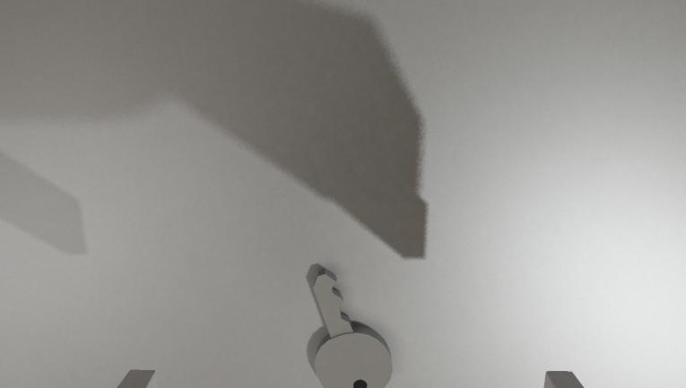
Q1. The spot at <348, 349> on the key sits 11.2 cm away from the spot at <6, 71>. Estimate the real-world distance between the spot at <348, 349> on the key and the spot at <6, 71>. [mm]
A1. 112mm.

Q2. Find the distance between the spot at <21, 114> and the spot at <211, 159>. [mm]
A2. 48mm.

